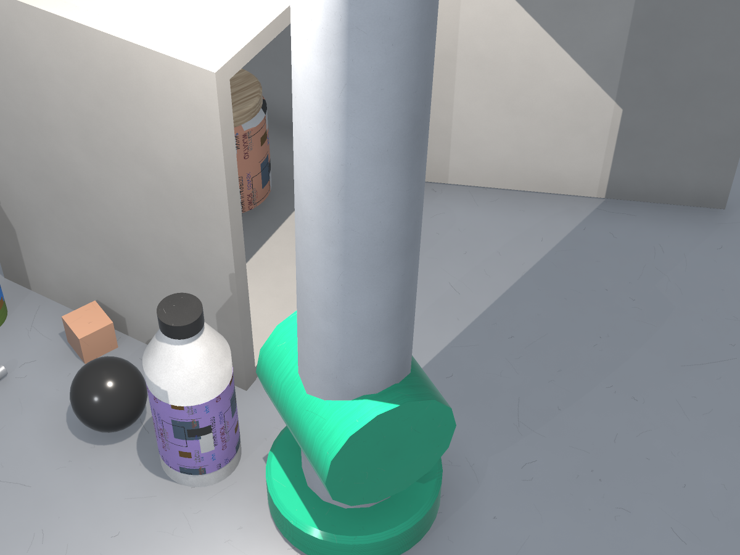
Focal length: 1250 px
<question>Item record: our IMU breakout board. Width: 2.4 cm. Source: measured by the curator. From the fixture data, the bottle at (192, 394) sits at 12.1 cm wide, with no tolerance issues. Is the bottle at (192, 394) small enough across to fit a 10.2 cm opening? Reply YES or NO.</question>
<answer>NO.</answer>
